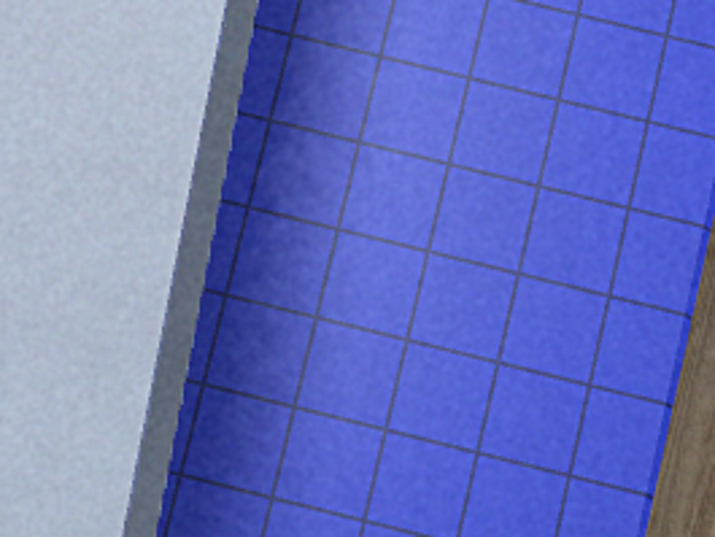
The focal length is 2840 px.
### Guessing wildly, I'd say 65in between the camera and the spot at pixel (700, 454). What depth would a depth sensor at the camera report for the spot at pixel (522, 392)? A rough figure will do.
24in.

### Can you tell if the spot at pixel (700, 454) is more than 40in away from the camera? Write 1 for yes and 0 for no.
1

